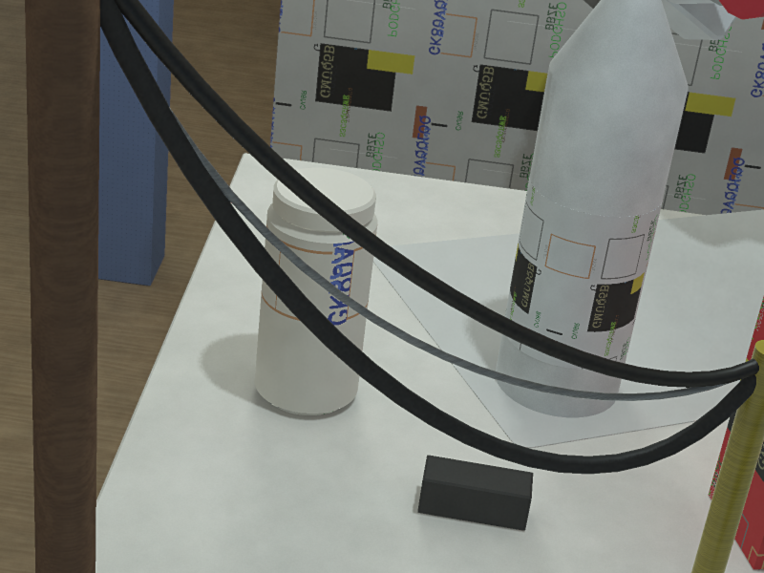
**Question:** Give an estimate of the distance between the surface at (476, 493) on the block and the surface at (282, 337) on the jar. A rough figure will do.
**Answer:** About 16cm, straight-line.

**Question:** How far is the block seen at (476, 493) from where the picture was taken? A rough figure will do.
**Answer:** It's 84cm away.

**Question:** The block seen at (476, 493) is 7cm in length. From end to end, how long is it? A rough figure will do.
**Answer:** No need to estimate: it's 7cm.

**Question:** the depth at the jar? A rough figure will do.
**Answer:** The camera is 97cm from the jar.

